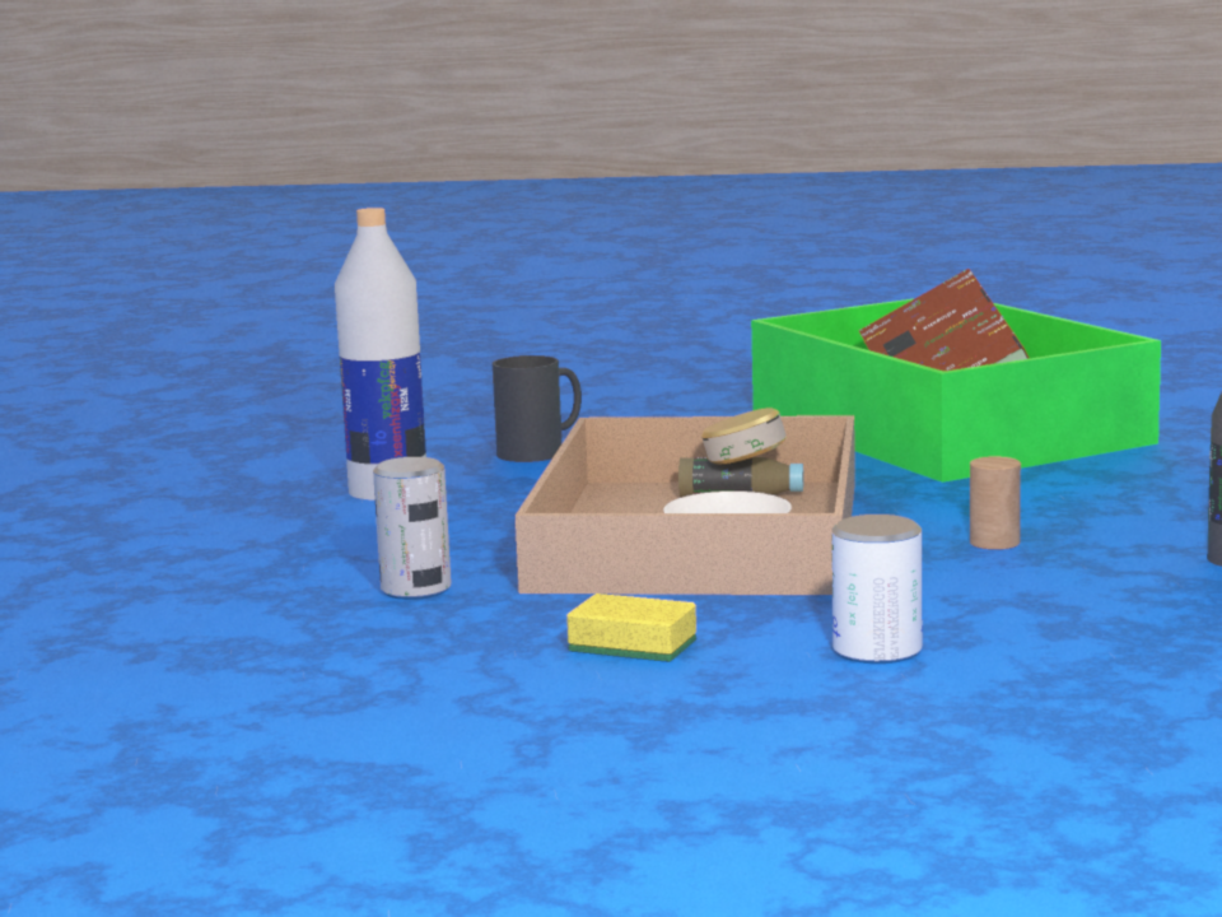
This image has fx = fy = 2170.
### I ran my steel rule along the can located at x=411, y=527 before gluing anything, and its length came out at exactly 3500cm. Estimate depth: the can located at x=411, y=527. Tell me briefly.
About 199cm.

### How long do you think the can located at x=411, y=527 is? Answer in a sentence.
3500cm can't be right. It looks like about 13cm.

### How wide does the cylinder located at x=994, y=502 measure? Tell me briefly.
Something like 5cm.

